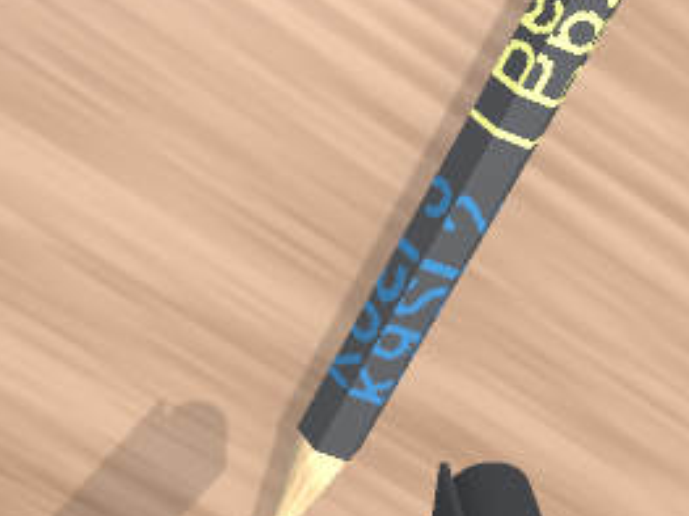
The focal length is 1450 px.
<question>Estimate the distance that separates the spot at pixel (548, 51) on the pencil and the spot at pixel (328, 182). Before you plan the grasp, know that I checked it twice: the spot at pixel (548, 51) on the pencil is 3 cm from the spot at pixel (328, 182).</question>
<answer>3 cm</answer>
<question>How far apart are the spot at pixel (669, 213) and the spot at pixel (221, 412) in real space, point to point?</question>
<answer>6 cm</answer>
